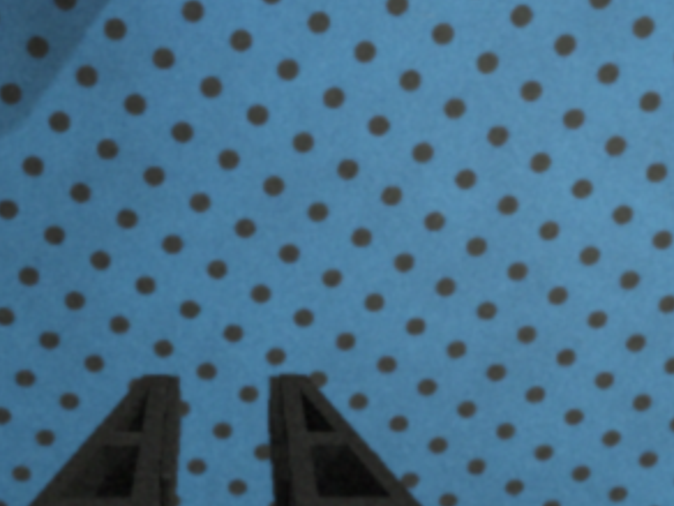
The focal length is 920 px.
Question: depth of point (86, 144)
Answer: 16.6 inches

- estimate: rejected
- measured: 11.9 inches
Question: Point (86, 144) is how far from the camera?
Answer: 11.9 inches

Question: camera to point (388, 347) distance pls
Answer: 13.8 inches

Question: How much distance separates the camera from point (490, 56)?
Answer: 12.2 inches

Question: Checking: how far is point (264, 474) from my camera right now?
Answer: 14.5 inches

